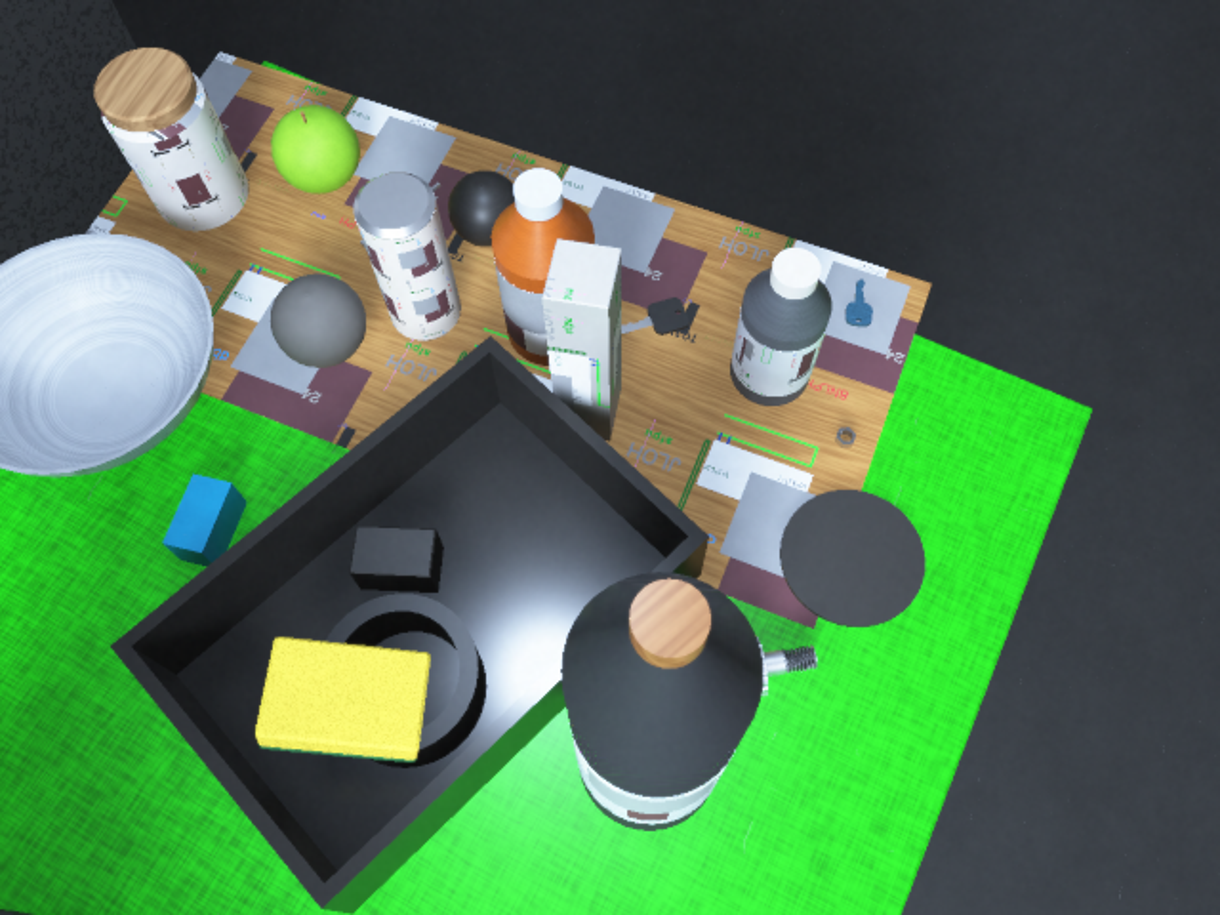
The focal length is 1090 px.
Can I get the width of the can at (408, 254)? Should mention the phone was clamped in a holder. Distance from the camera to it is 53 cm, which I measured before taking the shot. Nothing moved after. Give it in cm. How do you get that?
Depth = 53.0 cm (as stated)
Edge pixels: (374, 268), (444, 244)
Size in the image = sqrt((444 - 374)**2 + (268 - 244)**2) = 74 px
True size = depth * size in the image / focal length = 53.0 * 74 / 1090 = 3.6 cm
